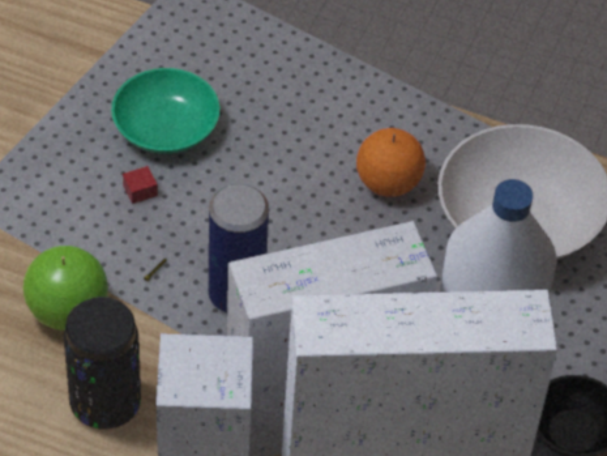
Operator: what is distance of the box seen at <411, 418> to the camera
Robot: Close to 5.3 ft.
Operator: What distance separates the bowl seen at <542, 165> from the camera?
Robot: Maybe 6.7 ft.
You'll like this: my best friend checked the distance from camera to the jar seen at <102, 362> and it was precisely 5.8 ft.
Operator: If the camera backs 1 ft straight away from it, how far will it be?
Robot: That comes to 6.8 ft.
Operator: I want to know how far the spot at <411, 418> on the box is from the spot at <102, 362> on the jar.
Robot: I get 1 ft.
